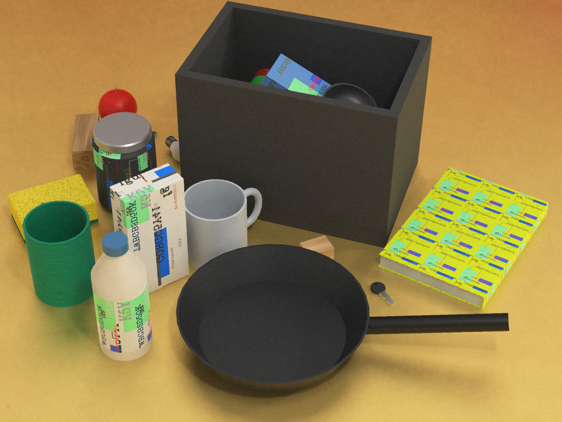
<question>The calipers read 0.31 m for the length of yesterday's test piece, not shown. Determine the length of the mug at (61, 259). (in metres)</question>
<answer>Around 0.14 m</answer>
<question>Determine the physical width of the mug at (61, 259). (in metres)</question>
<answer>Around 0.08 m</answer>
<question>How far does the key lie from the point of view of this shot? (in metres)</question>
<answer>Around 1.47 m</answer>
